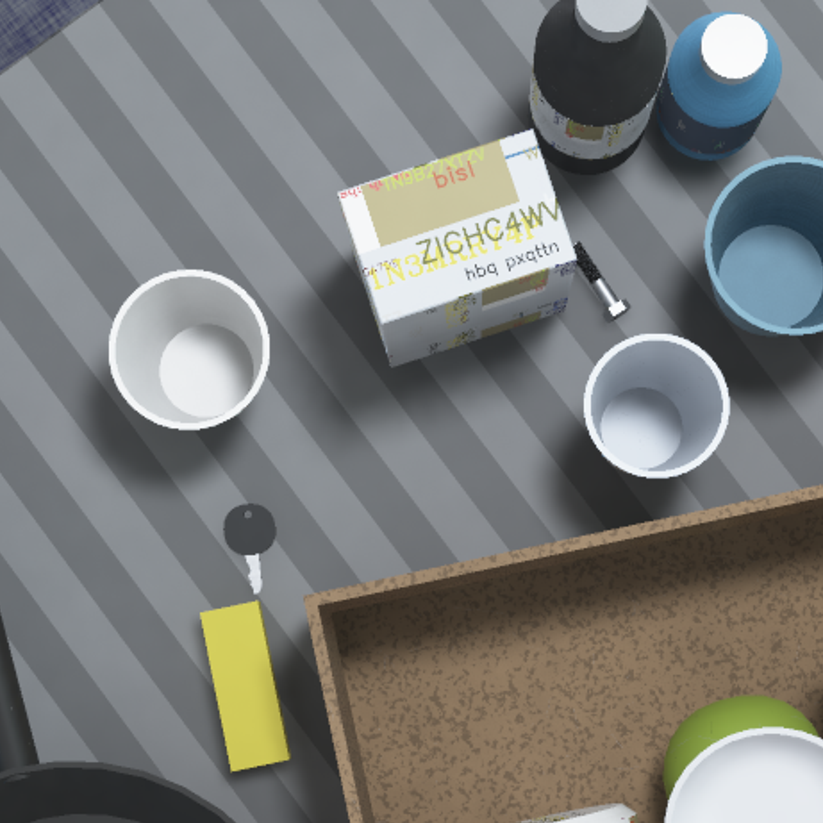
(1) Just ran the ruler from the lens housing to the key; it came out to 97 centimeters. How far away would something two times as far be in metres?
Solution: 1.94 m
